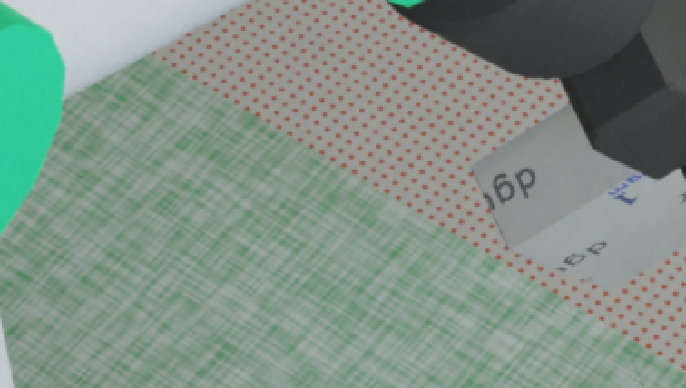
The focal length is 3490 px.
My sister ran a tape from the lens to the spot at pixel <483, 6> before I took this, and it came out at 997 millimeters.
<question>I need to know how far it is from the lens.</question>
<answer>997 millimeters</answer>
